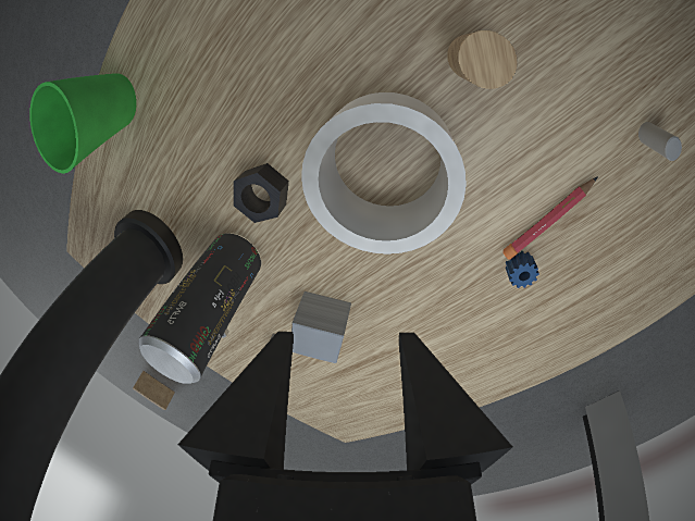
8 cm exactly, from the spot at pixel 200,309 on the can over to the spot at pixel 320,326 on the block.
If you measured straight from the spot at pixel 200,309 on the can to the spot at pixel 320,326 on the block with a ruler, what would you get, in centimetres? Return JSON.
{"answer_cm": 8}

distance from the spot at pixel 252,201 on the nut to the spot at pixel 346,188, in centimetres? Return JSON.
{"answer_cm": 5.6}

